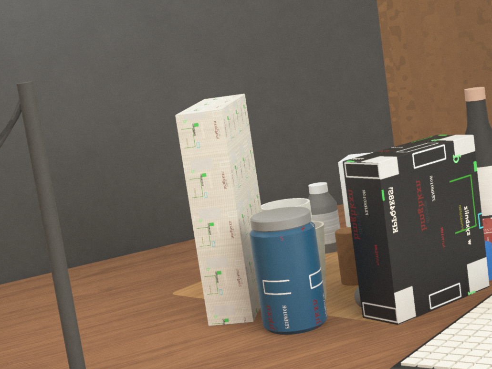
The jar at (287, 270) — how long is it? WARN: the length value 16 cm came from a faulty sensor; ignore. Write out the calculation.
Depth ≈ 130.2 cm
Edges: (279, 208), (297, 333)
Size in pixels = √((297 − 279)² + (333 − 208)²) = 126 px
Focal length ≈ 1050 px
Real size = depth × size in pixels ÷ focal length = 130.2 × 126 ÷ 1050 = 15.6 cm
